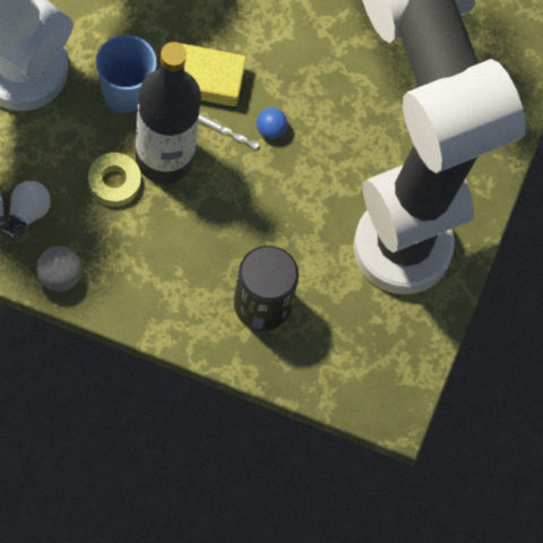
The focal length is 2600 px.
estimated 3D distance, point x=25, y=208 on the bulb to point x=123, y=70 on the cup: 0.24 meters
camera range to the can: 3.17 meters
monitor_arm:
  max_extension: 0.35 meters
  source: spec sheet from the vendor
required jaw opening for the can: 0.07 meters
